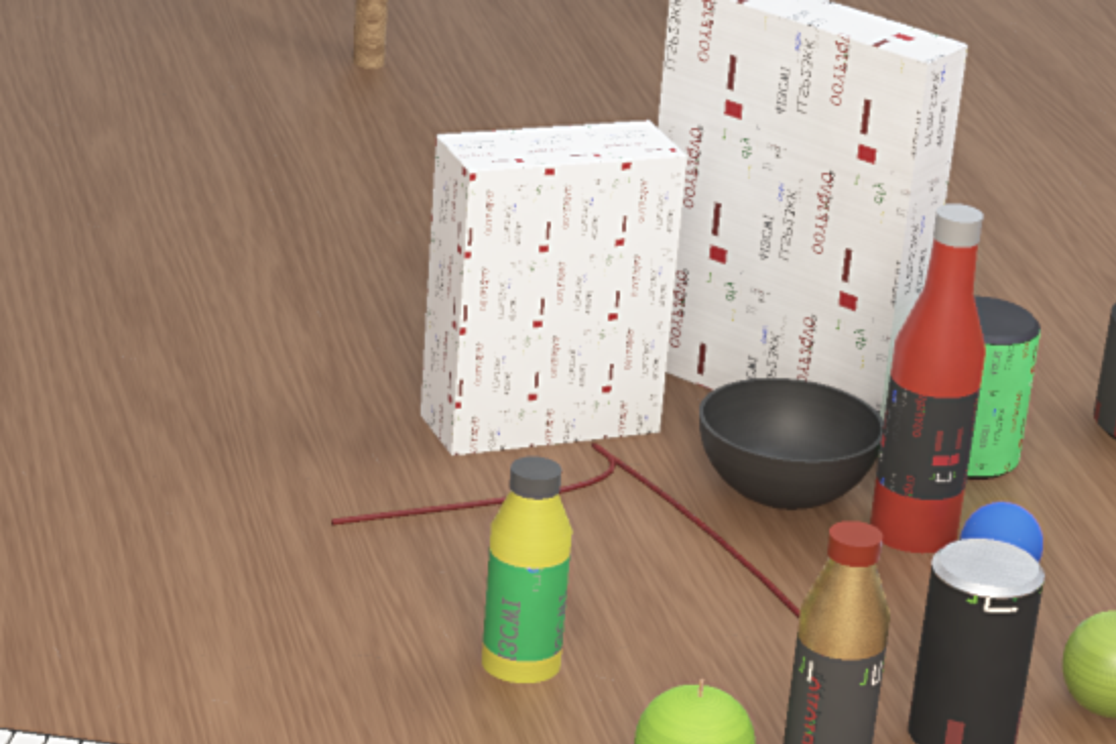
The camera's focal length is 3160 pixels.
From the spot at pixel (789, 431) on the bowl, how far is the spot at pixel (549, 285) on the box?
0.2 m
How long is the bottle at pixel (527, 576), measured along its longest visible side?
0.14 m
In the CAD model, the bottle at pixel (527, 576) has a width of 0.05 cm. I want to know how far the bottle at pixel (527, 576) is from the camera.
1.86 m
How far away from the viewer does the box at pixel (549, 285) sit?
2.11 m
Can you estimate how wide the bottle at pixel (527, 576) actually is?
That 0.05 cm doesn't fit this picture. I'd estimate 0.05 m.
